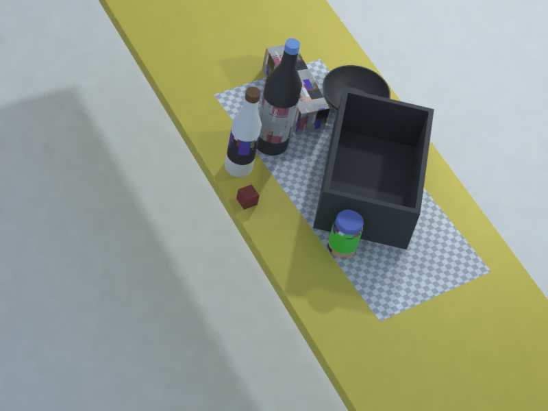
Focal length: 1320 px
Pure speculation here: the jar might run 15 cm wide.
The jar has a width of 6 cm.
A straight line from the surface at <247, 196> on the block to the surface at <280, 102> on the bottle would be 21 cm long.
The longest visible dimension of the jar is 10 cm.
